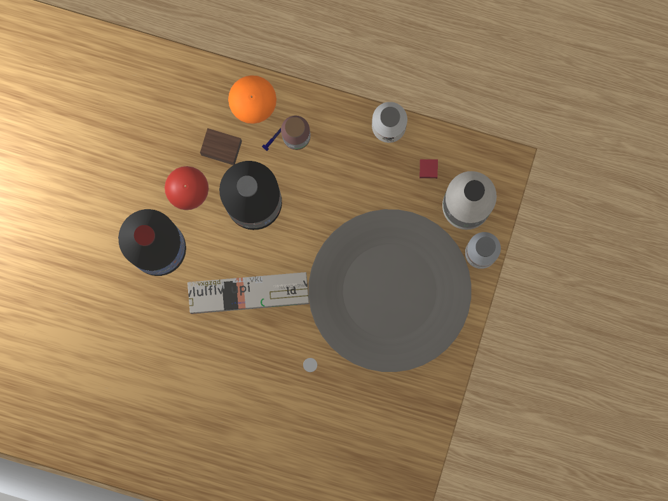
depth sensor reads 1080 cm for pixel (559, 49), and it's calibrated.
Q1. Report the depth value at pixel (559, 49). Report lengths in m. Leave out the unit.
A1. 10.8

